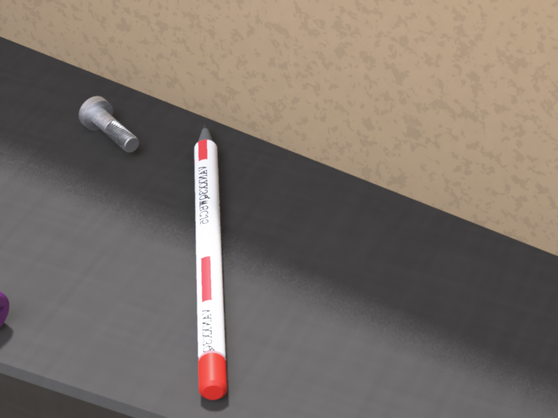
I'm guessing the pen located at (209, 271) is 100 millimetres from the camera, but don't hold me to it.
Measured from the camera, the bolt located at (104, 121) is 479 millimetres away.
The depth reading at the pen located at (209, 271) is 420 millimetres.
